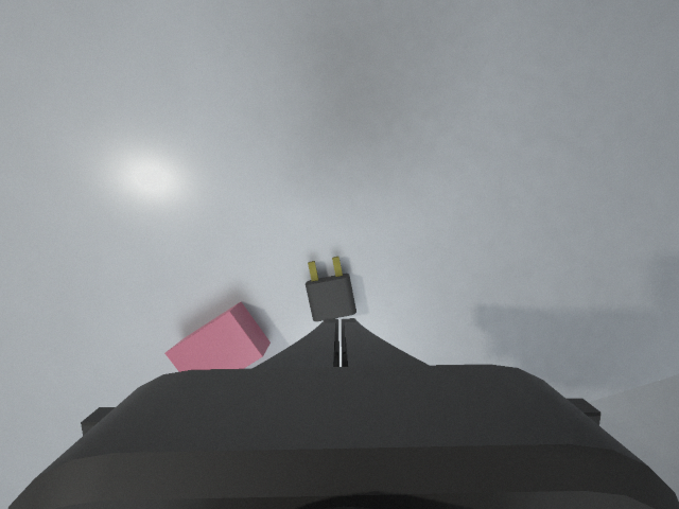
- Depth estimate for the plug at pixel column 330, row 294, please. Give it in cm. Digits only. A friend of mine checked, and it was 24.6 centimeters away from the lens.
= 24.6
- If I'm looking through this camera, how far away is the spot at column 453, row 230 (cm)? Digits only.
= 25.5
